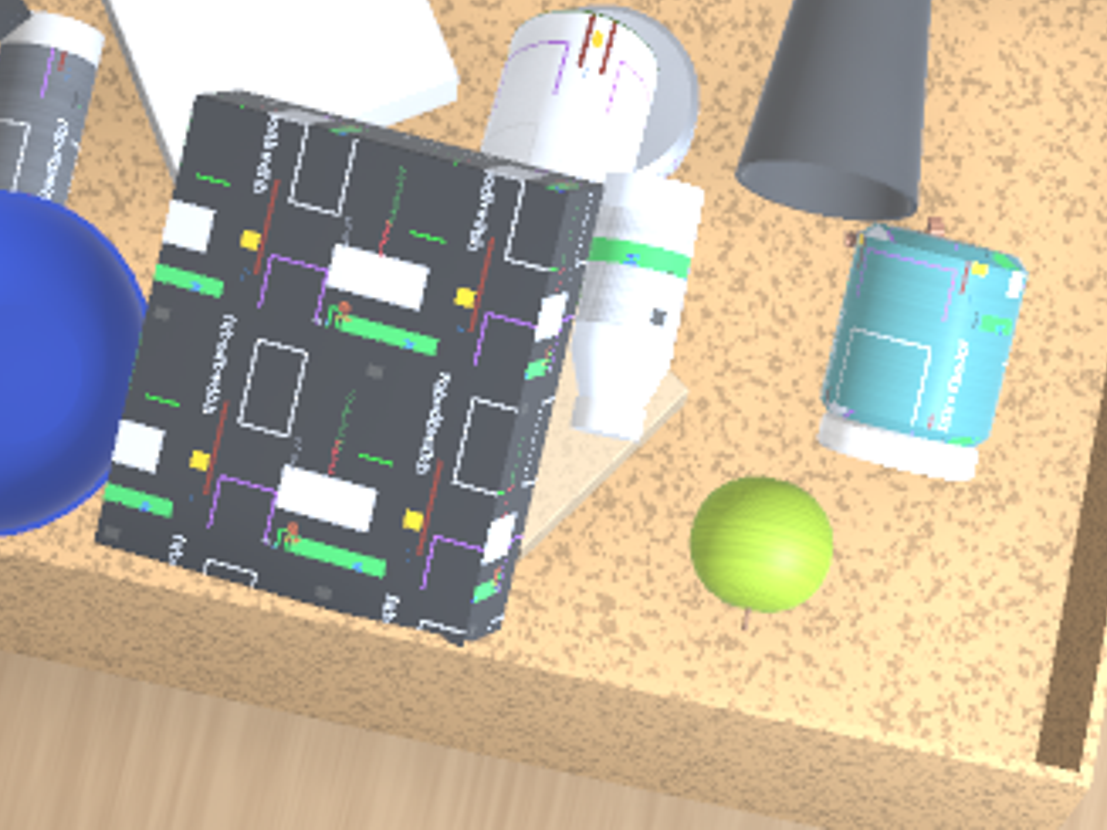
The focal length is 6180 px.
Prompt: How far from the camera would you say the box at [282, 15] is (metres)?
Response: 2.75 meters.

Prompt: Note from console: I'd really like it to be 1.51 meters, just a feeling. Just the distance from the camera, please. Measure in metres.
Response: 2.75 meters.

